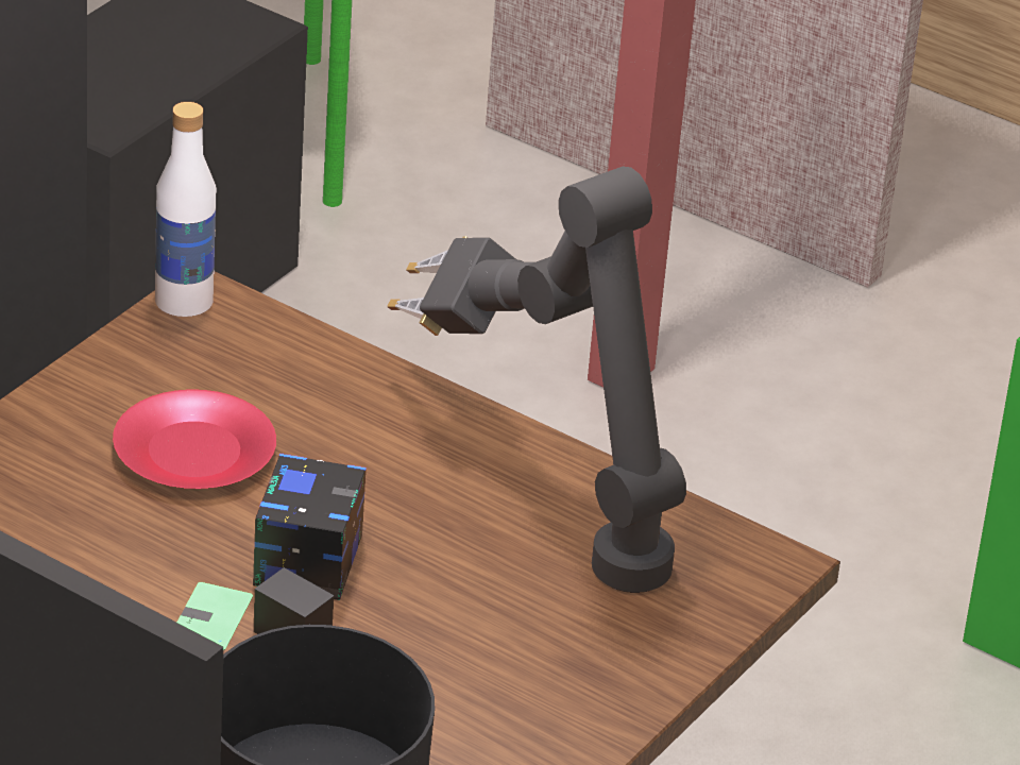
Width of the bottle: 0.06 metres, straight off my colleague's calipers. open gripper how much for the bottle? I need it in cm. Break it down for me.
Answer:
Physical size ≈ 6.0 cm (from the question)
No estimate is needed, so the answer is 6.0 cm.
